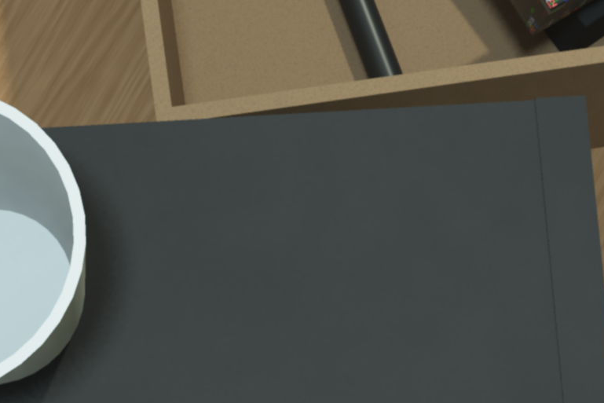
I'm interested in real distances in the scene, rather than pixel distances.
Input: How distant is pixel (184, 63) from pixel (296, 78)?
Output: 8.3 cm
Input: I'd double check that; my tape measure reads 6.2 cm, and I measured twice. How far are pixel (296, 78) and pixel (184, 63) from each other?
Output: 6.2 cm
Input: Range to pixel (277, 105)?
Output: 65.8 cm
